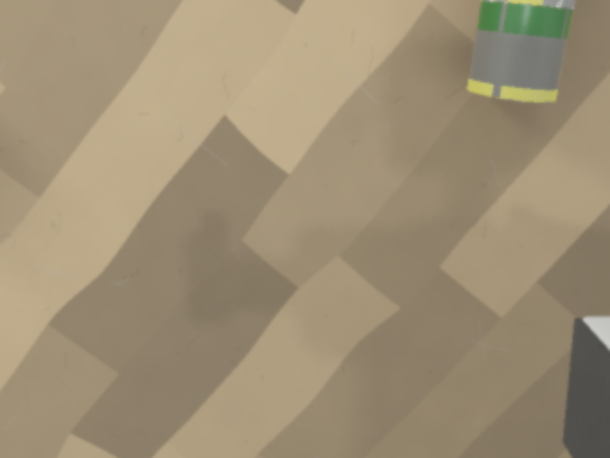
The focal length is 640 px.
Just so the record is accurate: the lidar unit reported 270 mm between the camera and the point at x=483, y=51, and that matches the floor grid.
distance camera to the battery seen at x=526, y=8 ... 254 mm
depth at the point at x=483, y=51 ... 270 mm
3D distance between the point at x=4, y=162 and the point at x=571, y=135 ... 279 mm
